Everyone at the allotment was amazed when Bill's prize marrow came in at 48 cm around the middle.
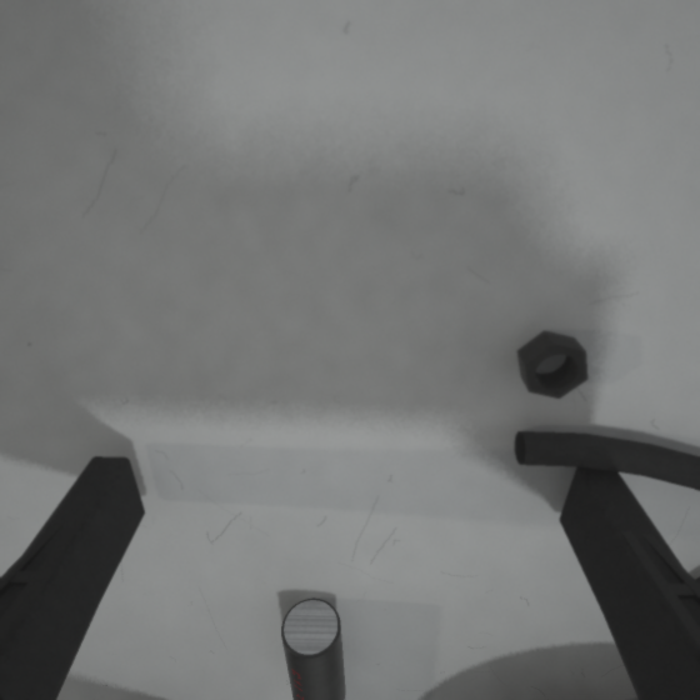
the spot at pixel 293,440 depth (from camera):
9 cm
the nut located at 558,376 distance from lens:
8 cm
